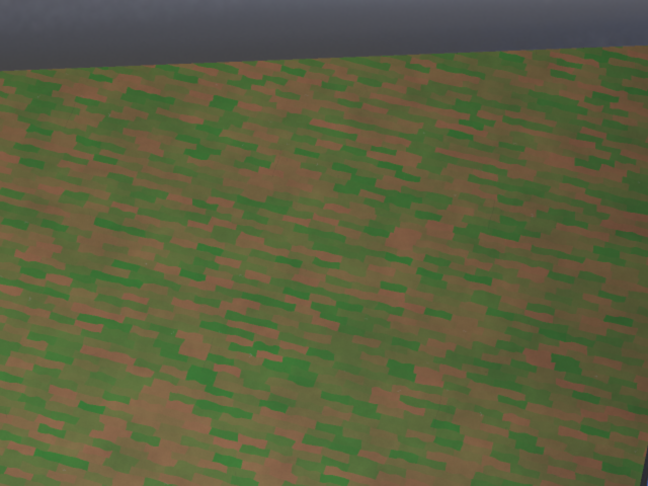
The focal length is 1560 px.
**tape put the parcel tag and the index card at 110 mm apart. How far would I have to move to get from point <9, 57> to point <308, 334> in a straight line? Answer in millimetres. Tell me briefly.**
1319 mm

